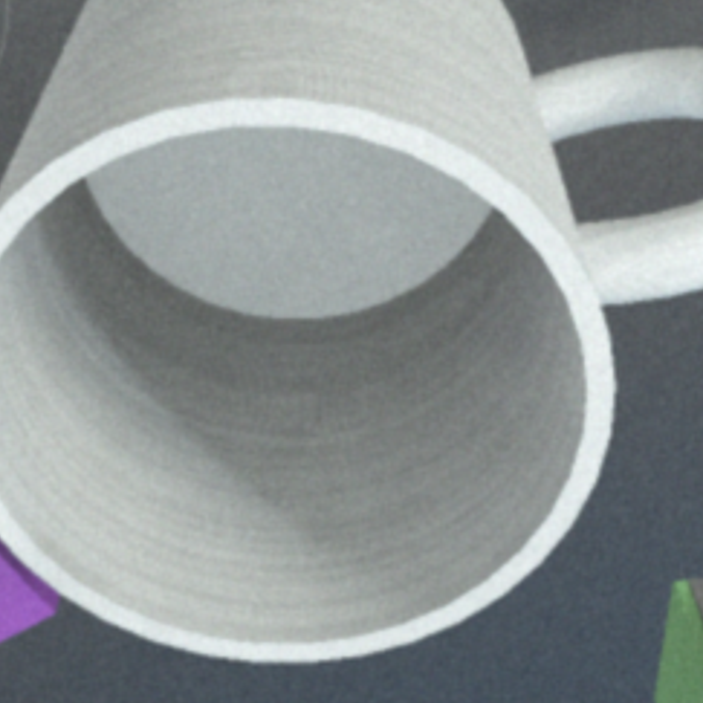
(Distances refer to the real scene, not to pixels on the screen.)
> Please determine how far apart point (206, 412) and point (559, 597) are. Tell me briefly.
Estimated: 102 mm.
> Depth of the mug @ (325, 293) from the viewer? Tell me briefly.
Roughly 255 mm.
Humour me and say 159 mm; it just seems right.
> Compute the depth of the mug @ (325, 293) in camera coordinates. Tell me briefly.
Estimated at 255 mm.
